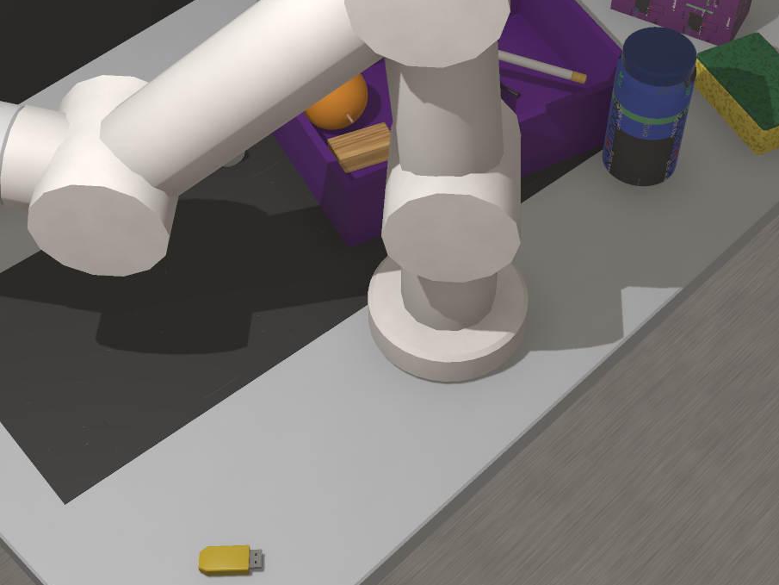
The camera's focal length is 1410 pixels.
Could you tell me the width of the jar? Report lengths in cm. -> 6.6 centimeters
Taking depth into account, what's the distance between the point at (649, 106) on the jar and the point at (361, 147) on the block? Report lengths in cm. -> 26.1 centimeters
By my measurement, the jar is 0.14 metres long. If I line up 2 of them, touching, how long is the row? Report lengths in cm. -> 28 centimeters
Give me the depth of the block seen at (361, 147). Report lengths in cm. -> 120.4 centimeters
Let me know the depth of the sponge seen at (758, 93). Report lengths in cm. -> 124 centimeters
